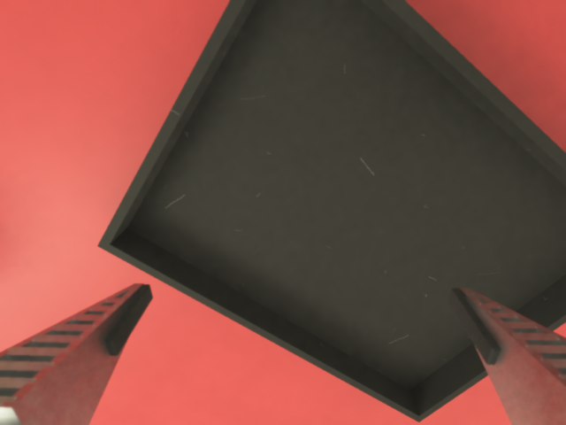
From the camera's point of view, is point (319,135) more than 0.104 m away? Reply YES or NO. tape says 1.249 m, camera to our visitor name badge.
YES.
